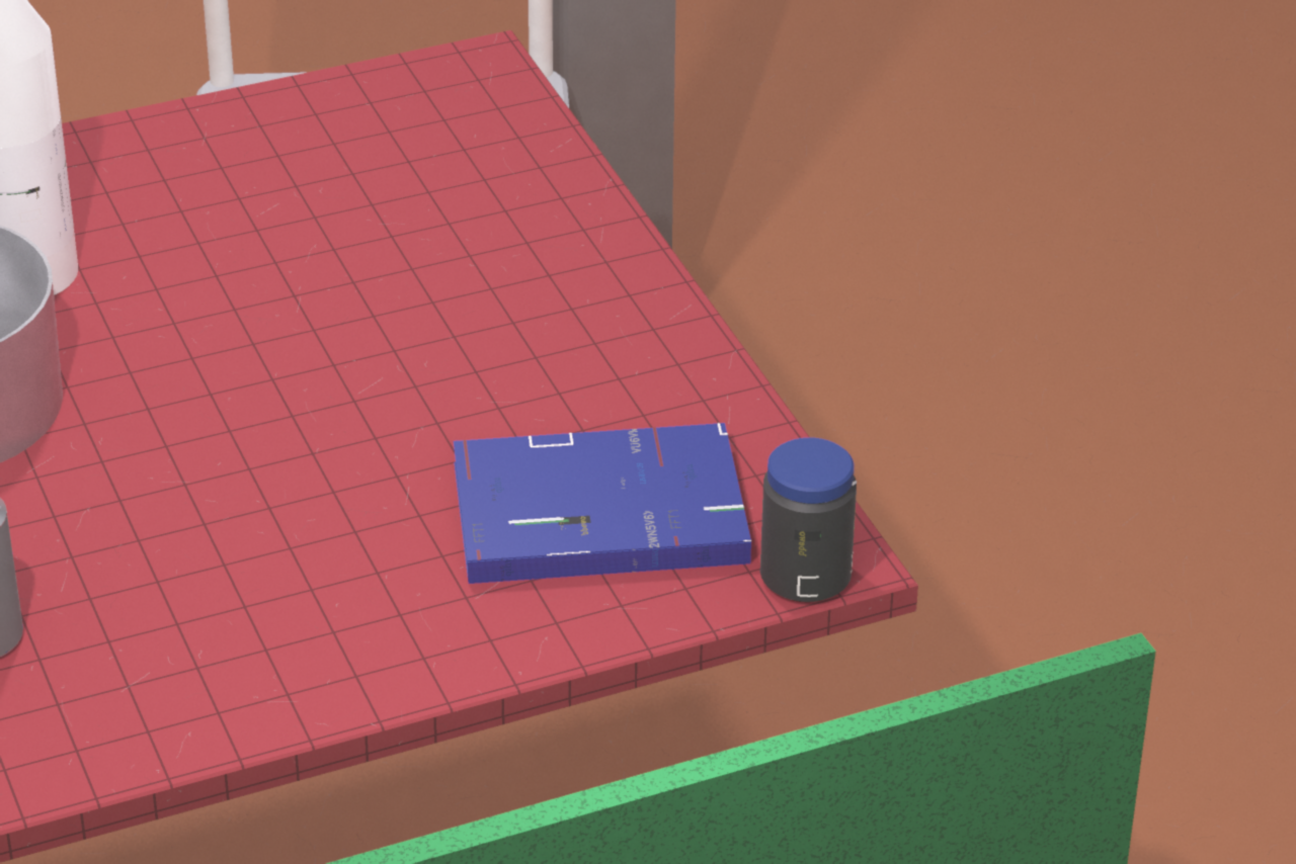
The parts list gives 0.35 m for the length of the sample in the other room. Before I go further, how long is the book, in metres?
0.22
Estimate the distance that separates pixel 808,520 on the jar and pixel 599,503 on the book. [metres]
0.19
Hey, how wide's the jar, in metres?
0.07
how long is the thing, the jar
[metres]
0.12
